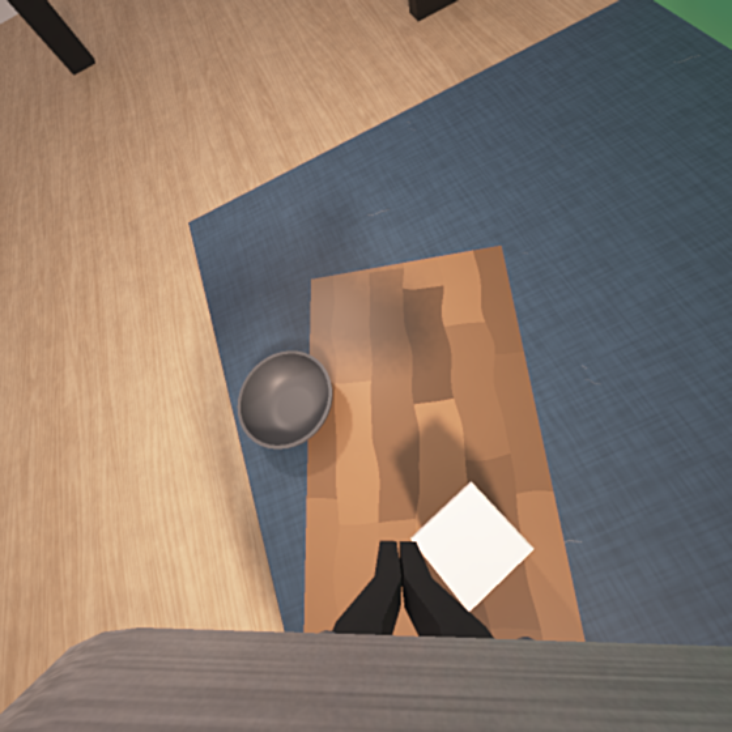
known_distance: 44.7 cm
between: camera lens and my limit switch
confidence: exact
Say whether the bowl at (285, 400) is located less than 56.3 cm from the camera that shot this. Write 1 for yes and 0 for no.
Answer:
1
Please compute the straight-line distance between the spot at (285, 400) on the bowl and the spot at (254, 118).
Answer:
184.6 cm
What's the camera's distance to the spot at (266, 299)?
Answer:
43.5 cm
